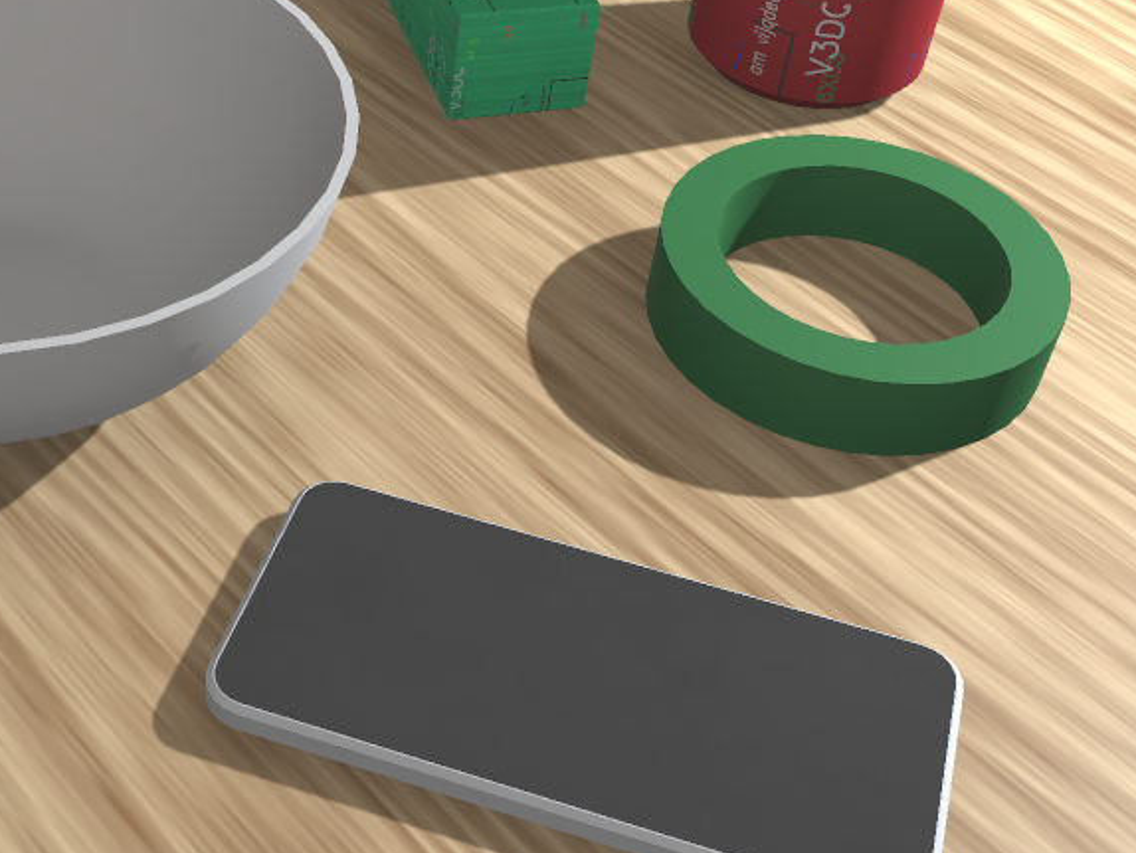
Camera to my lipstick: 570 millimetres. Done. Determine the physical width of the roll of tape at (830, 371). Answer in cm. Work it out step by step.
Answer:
Distance: about 48.4 cm
Edges: (658, 242), (1052, 349)
Apparent size = sqrt((1052 - 658)^2 + (349 - 242)^2) = 408 px
Focal length: about 1910 px
Physical size = distance * apparent size / focal length = 48.4 * 408 / 1910 = 10.3 cm
